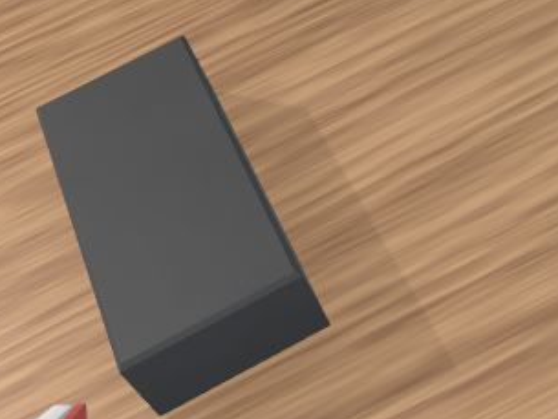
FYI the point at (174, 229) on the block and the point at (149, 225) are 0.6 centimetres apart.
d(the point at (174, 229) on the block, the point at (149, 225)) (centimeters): 0.6
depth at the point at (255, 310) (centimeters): 20.8
